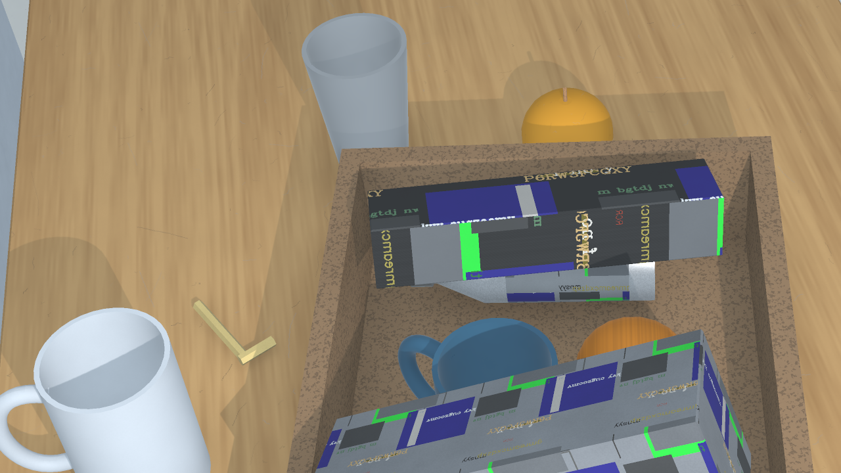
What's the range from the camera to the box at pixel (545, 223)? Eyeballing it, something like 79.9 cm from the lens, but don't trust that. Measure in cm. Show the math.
Real size: about 19.6 cm
Endpoints: (371, 239), (723, 205)
Apparent size = sqrt((723 - 371)^2 + (239 - 205)^2) = 354 px
Focal length: about 1510 px
Distance = focal length * real size / apparent size = 1510 * 19.6 / 354 = 83.6 cm
